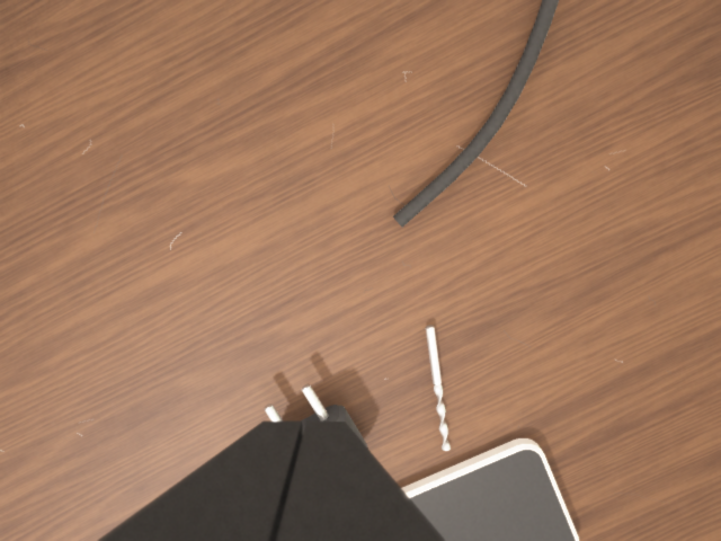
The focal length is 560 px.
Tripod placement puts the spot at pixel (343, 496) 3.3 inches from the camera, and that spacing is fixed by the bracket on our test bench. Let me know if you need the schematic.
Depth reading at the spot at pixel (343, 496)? 3.3 inches.
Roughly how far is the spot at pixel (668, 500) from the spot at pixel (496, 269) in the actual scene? ~6.2 inches.
